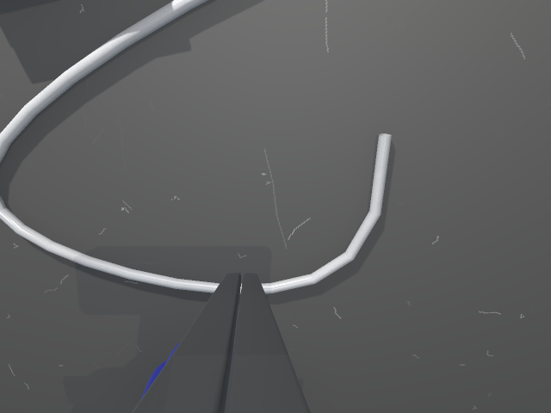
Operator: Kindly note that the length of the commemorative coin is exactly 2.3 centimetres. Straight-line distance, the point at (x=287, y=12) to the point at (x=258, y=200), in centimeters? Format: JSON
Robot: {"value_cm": 8.3}
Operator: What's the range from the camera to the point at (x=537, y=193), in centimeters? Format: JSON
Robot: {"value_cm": 17.5}
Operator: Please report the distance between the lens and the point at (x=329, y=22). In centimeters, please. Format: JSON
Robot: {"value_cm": 15}
